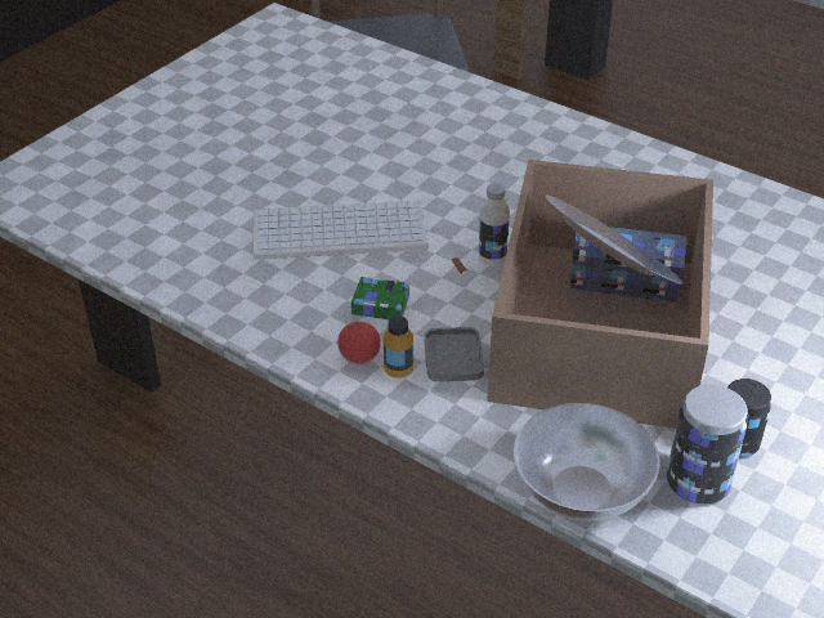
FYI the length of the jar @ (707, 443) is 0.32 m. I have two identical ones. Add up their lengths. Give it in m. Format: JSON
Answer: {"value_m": 0.64}
